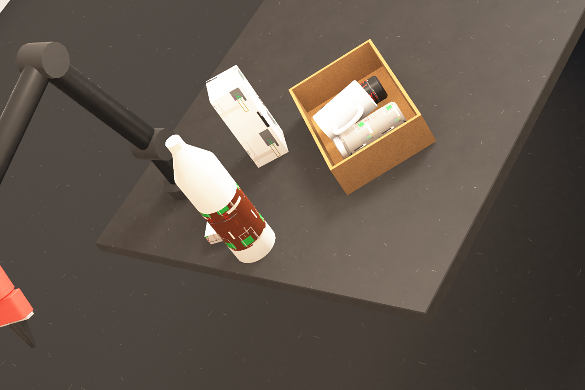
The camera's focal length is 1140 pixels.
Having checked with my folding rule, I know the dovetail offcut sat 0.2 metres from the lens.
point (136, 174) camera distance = 3.99 metres
